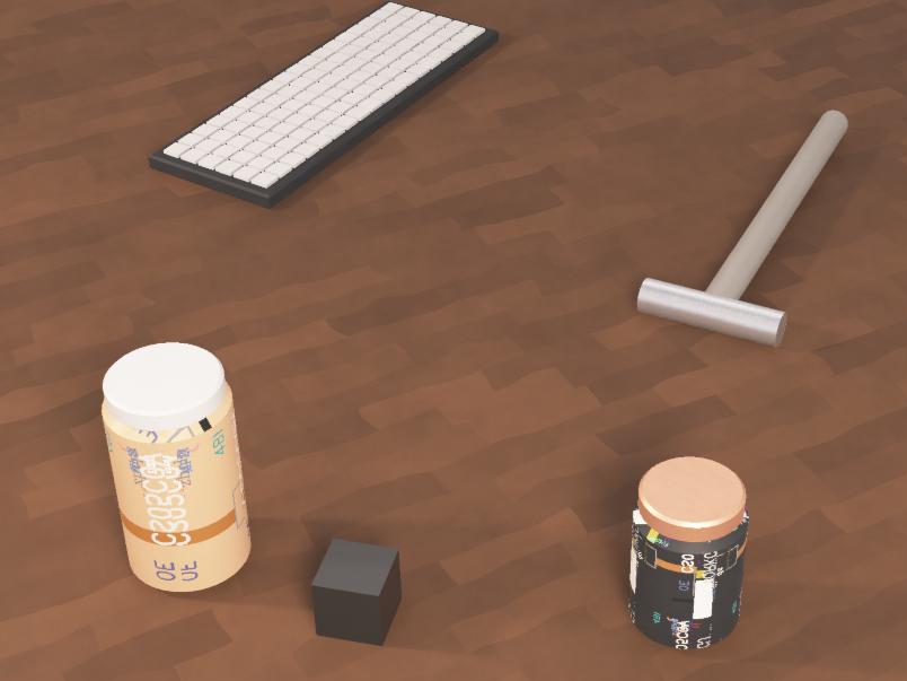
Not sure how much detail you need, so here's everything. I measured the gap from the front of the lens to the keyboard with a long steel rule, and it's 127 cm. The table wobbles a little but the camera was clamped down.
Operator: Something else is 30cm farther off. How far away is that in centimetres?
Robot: 157cm
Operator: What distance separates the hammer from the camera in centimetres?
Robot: approximately 110.6cm
